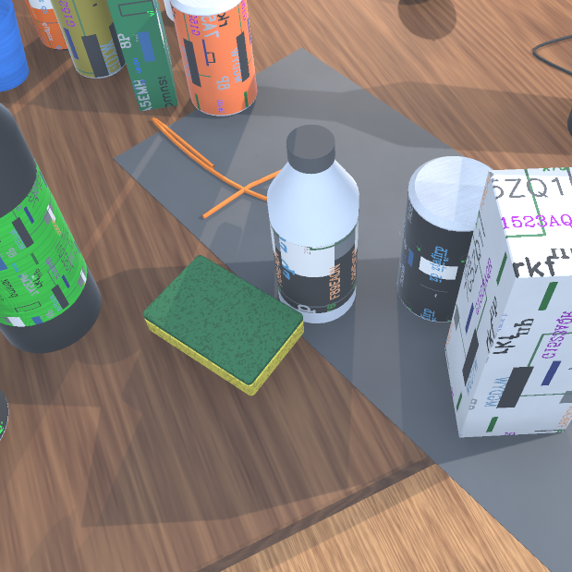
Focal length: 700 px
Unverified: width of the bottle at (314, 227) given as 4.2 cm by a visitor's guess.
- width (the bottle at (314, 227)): 5.9 cm
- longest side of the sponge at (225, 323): 10.4 cm
